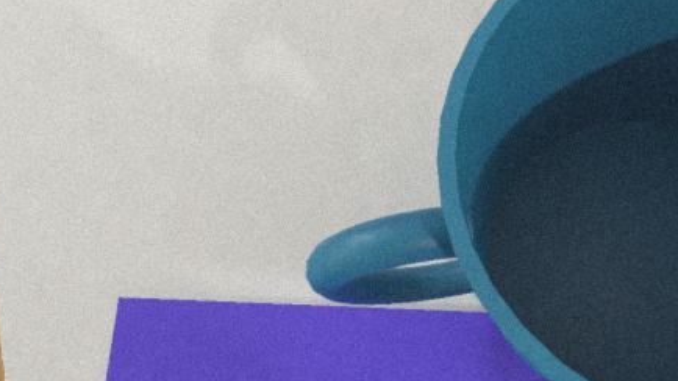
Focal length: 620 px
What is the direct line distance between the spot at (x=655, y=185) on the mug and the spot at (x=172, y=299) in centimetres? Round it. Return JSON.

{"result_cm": 16}

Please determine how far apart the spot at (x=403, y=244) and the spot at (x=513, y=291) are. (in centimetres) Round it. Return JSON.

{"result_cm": 8}

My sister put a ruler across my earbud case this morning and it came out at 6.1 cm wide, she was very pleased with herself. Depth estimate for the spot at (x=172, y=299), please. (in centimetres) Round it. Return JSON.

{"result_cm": 22}

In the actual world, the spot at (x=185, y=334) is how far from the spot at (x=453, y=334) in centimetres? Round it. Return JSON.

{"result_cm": 9}

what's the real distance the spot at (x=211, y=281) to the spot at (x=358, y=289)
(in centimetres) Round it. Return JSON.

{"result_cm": 9}

